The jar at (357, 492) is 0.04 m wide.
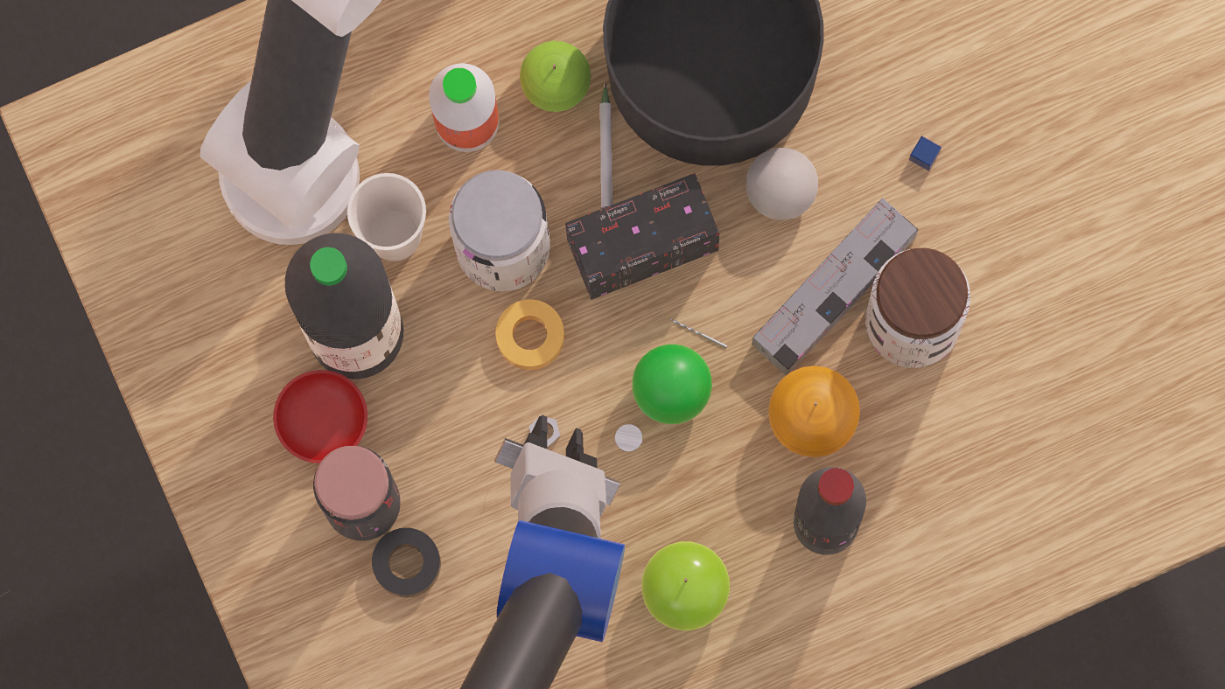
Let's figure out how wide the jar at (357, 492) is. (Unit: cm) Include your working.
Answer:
Actual size = 4.0 cm (from the question)
There's nothing to calculate: the width is 4.0 cm.
